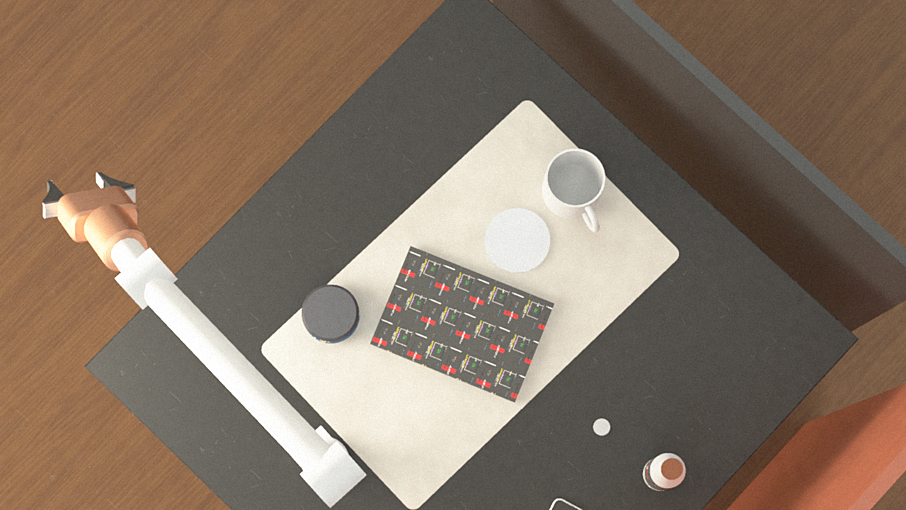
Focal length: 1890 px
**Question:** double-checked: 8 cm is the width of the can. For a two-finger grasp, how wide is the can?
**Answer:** 8 cm.

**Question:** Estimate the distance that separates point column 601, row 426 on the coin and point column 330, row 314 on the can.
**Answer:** Around 41 cm.

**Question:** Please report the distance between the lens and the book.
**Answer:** Around 266 cm.

